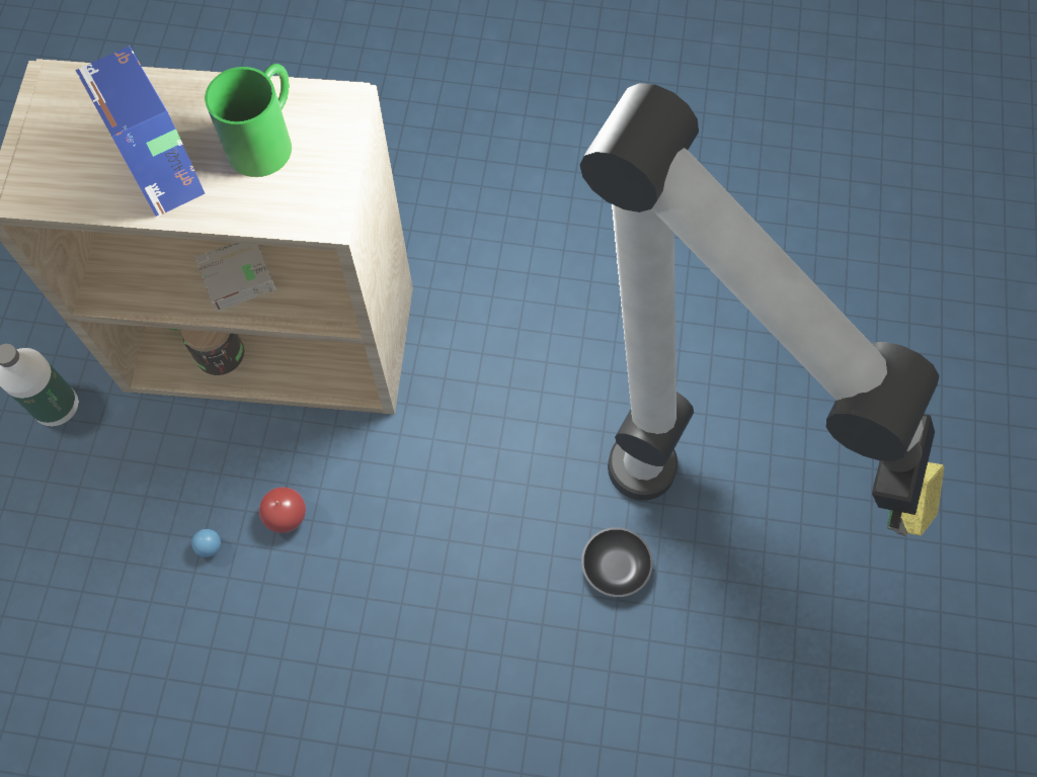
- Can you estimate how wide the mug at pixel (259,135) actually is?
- 0.08 m
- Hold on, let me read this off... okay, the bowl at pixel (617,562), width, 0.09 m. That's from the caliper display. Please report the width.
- 0.09 m
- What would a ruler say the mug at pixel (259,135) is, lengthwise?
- 0.11 m
